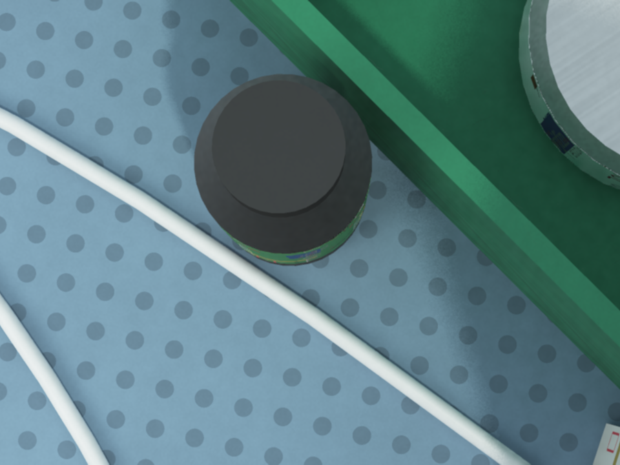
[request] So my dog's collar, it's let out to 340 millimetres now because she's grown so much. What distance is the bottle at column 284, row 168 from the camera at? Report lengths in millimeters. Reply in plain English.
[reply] Estimated at 393 millimetres.
